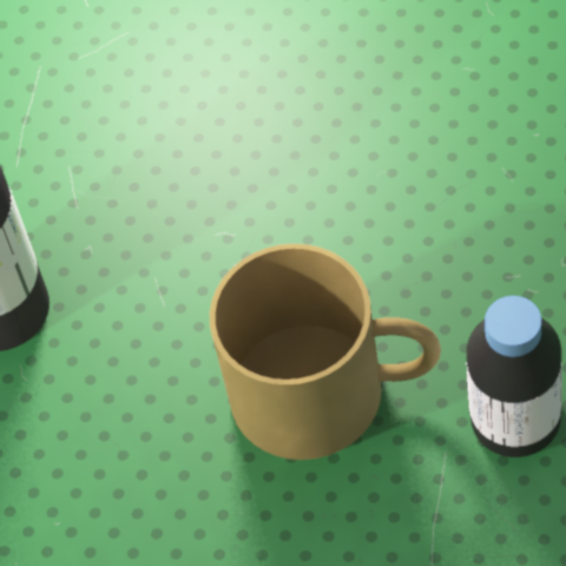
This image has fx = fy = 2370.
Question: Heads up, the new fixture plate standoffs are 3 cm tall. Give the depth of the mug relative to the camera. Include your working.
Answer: Actual size ≈ 12.1 cm
Opposite edges: (228, 272), (373, 418)
Size in the image = sqrt((373 - 228)^2 + (418 - 272)^2) = 206 px
Distance = focal length * actual size / size in the image = 2370 * 12.1 / 206 = 139.2 cm
